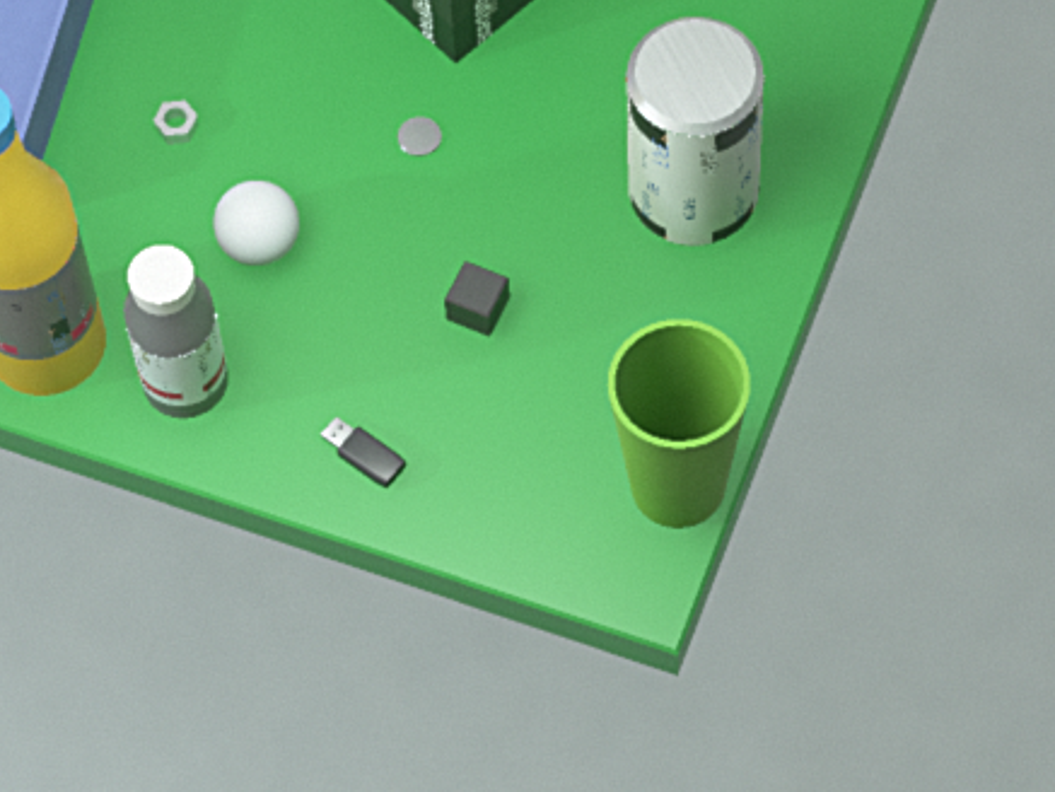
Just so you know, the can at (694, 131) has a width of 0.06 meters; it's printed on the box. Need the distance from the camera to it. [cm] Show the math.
Actual span = 6.0 cm (from the question)
Edge pixels: (628, 131), (759, 131)
Span in pixels = 759 − 628 = 131 px
Focal length ≈ 4100 px
Distance from the camera = focal length × actual span / span in pixels = 4100 × 6.0 / 131 = 187.8 cm
